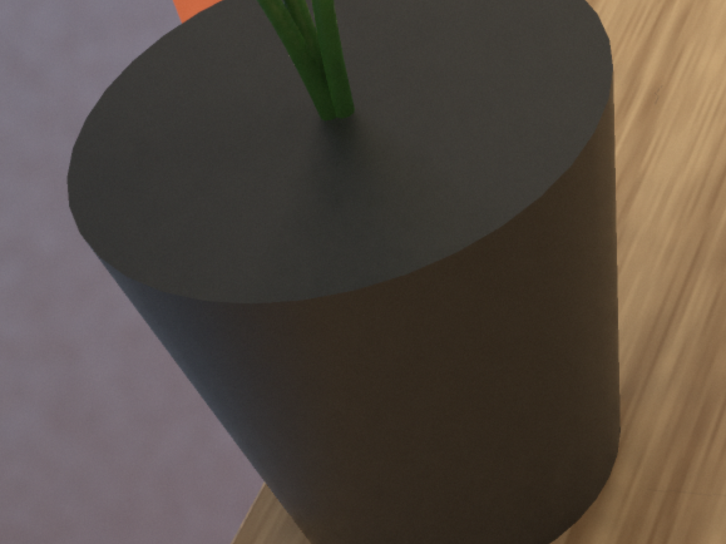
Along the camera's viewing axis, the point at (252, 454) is 42 centimetres out.
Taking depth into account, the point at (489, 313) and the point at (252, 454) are 7 centimetres apart.
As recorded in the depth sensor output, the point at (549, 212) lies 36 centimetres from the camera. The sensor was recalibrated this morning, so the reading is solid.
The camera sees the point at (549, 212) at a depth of 36 centimetres.
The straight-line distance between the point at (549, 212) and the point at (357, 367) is 4 centimetres.
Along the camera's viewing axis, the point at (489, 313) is 36 centimetres out.
